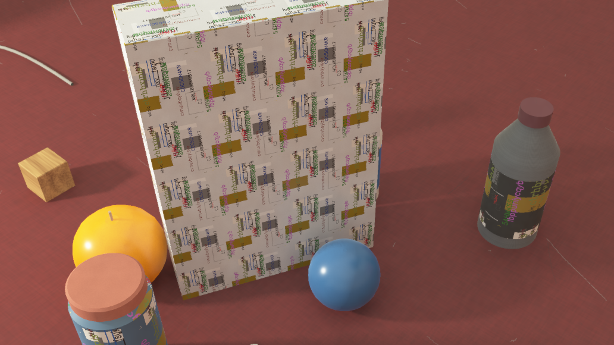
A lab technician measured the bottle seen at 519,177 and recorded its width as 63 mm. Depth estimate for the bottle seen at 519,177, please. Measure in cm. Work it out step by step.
True size ≈ 6.3 cm (as stated)
Endpoints: (489, 166), (552, 179)
Size in the image = sqrt((552 - 489)^2 + (179 - 166)^2) = 64 px
Focal length ≈ 720 px
Distance from the camera = focal length * true size / size in the image = 720 * 6.3 / 64 = 70.9 cm
